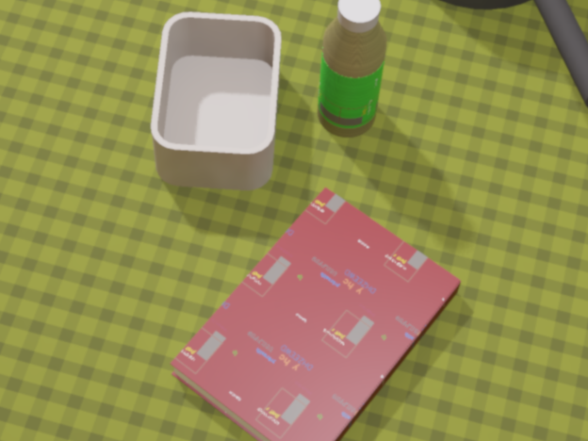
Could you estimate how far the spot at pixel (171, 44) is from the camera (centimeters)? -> 112.4 cm.
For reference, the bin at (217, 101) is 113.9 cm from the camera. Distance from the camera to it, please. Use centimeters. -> 113.9 cm.
